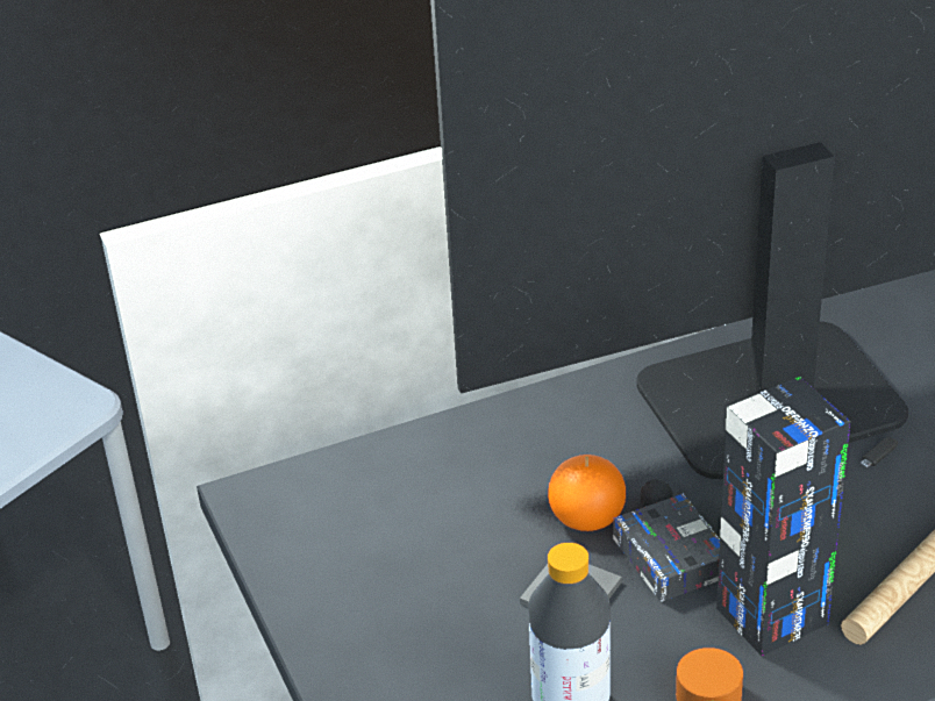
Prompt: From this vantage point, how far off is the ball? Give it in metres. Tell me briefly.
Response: About 1.63 m from the camera.

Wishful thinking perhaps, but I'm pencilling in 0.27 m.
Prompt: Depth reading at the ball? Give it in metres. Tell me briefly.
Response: 1.63 m.

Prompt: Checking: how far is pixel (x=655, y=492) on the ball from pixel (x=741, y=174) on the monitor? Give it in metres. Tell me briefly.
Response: My estimate is 0.28 m.

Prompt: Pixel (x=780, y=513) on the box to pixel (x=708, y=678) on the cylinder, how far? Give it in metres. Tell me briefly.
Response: Around 0.15 m.

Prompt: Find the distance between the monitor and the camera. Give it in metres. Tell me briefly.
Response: Around 1.58 m.

